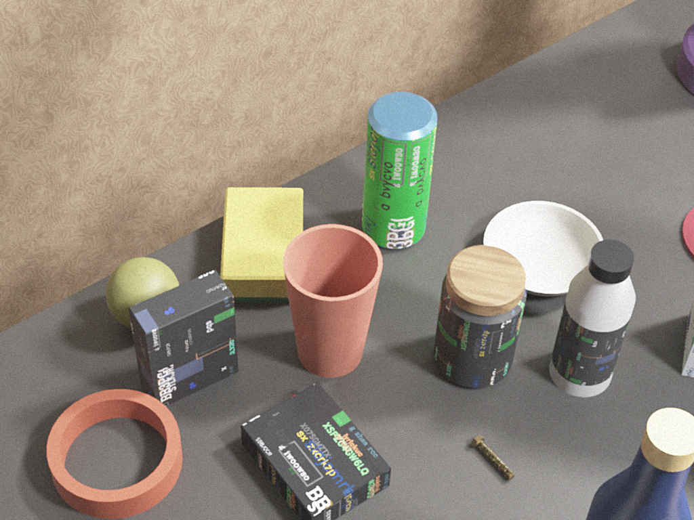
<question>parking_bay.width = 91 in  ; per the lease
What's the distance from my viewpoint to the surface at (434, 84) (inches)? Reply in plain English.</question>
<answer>The camera sees the surface at (434, 84) at a depth of 67.2 in.</answer>
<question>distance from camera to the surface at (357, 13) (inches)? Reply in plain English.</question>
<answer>The surface at (357, 13) sits 59.7 in from the camera.</answer>
